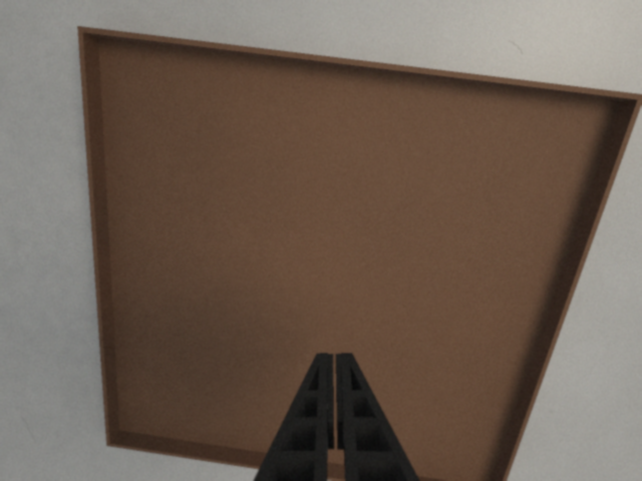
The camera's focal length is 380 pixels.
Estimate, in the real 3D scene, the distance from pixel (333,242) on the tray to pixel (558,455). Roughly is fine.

about 21 centimeters

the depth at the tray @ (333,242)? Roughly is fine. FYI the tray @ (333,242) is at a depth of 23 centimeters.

23 centimeters

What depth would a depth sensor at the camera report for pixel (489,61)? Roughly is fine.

about 20 centimeters

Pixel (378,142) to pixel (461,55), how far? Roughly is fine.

about 6 centimeters

